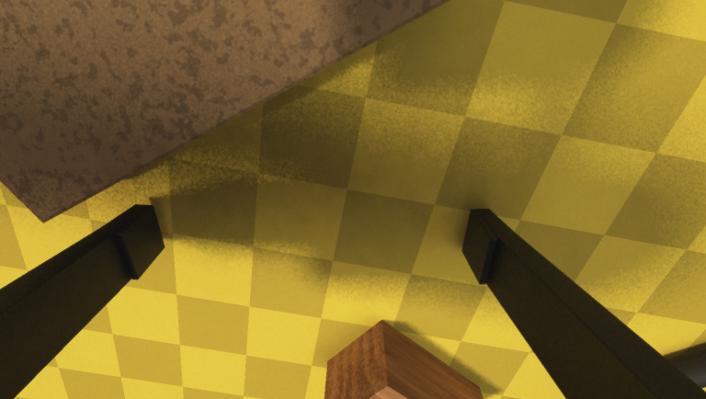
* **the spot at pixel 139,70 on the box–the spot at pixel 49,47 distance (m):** 0.018
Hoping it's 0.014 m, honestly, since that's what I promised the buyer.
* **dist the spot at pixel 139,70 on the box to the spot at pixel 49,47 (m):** 0.018
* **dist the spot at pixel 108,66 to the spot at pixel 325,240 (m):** 0.08
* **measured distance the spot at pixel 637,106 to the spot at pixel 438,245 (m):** 0.071
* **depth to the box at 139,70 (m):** 0.07
